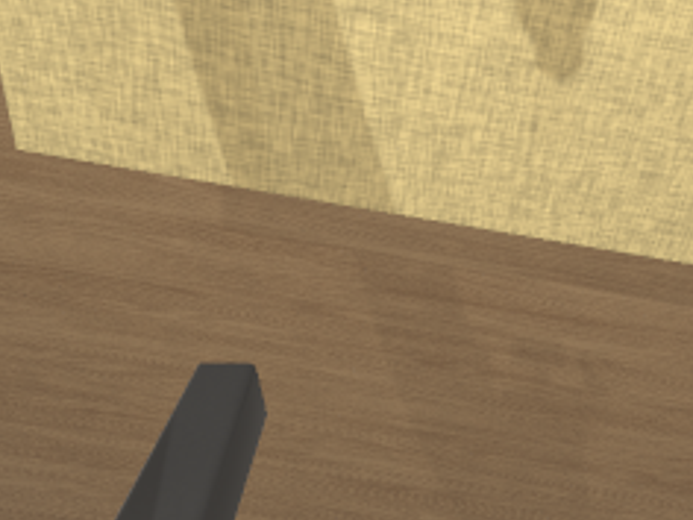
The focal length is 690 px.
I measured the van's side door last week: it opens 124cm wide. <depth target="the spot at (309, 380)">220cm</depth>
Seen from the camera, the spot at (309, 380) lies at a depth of 220cm.
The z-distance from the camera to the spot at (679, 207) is 63cm.
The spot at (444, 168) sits 66cm from the camera.
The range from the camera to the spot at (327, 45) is 61cm.
